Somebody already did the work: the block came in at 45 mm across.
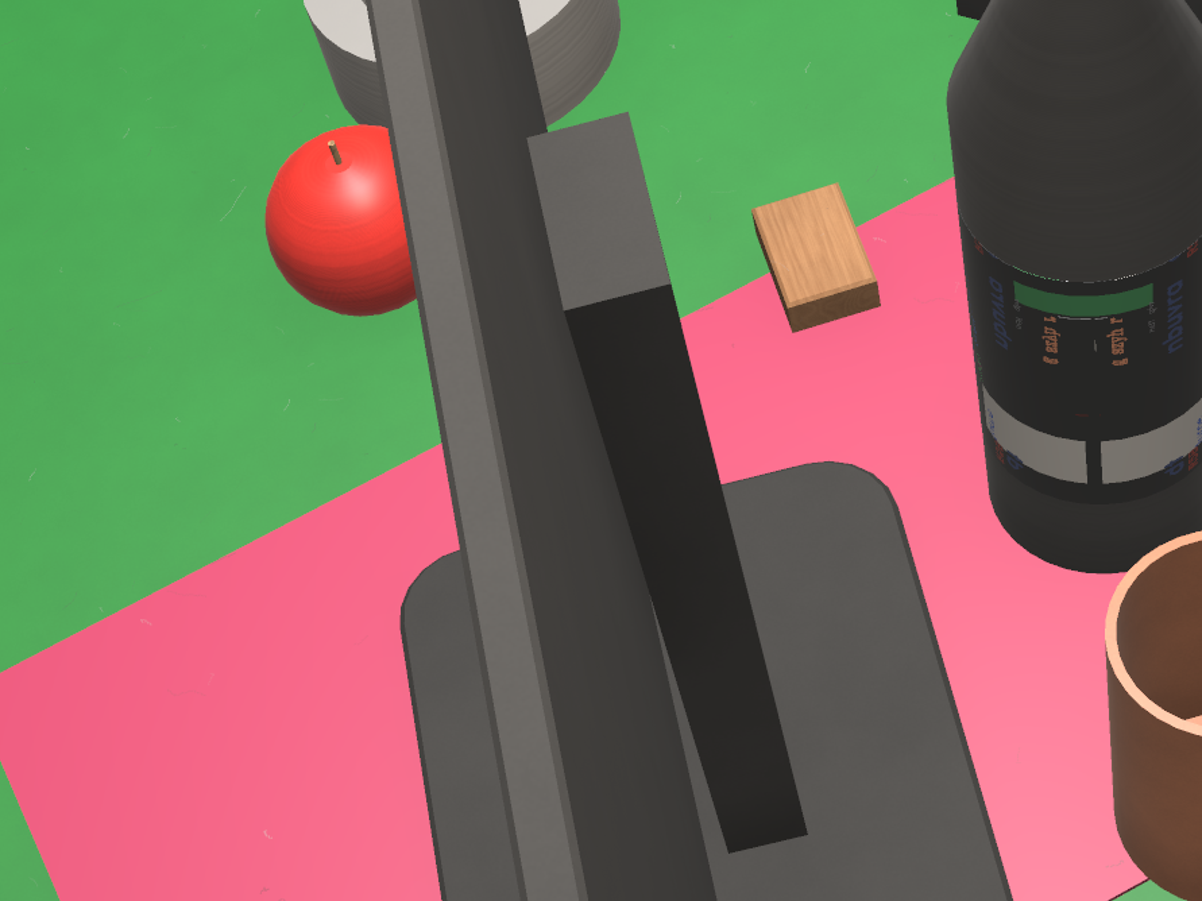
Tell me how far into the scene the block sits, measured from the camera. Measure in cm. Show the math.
Real span ≈ 4.5 cm (given)
Opposite edges: (770, 274), (859, 241)
Span in the image = √((859 − 770)² + (274 − 241)²) = 95 px
Focal length ≈ 2730 px
Distance = focal length × real span ÷ span in the image = 2730 × 4.5 ÷ 95 = 129.3 cm
